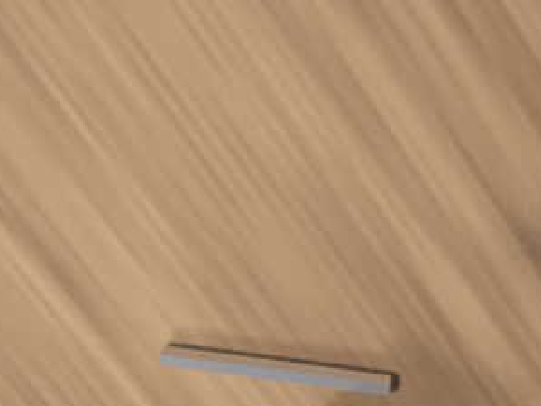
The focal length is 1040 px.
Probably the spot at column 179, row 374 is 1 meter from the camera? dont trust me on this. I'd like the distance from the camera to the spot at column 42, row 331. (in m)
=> Depth: 0.28 meters.
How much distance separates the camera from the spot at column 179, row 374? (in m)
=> 0.28 meters.
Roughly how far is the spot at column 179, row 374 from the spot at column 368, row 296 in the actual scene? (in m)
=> The distance is about 0.05 meters.
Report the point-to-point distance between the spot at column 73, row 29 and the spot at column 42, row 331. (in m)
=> Approximately 0.08 meters.
